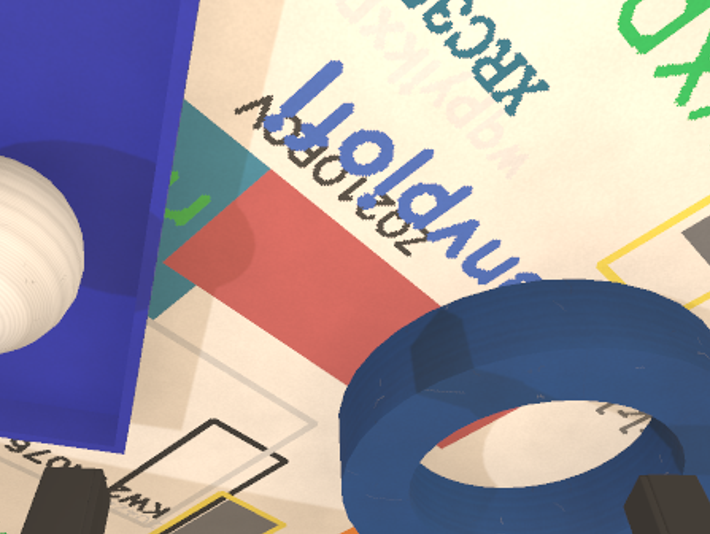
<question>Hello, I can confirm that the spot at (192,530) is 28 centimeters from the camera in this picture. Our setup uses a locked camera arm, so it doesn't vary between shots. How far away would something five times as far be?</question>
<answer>140 centimeters</answer>
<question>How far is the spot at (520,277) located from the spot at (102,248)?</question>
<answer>roughly 10 centimeters</answer>
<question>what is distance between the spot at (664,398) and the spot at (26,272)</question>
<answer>roughly 15 centimeters</answer>
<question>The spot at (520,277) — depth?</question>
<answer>roughly 21 centimeters</answer>
